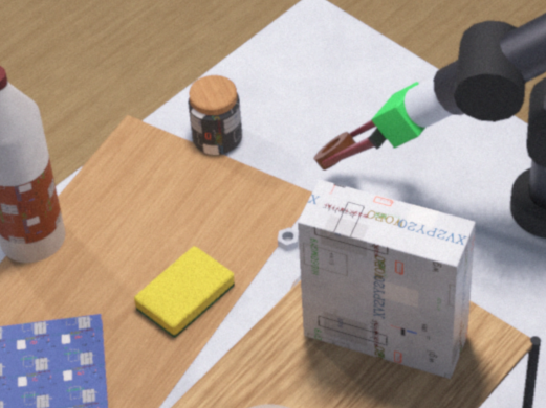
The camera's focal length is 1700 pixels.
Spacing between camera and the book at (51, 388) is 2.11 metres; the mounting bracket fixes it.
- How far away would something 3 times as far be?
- Going by the figure you gave, it's 6.33 metres.
